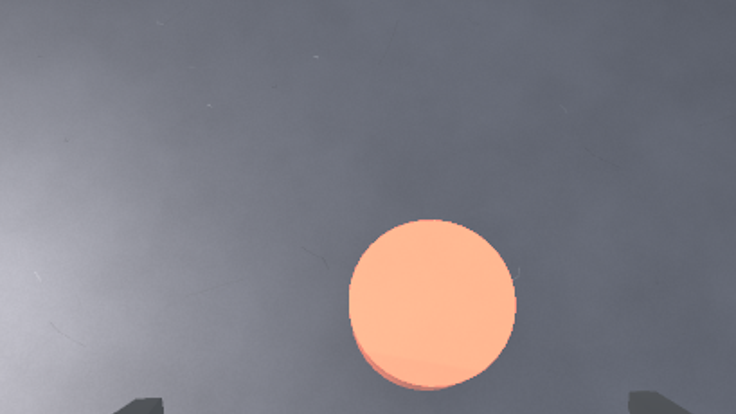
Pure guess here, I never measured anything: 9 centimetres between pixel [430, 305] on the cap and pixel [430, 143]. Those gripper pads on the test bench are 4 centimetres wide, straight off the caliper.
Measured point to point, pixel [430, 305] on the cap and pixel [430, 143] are 6.5 centimetres apart.
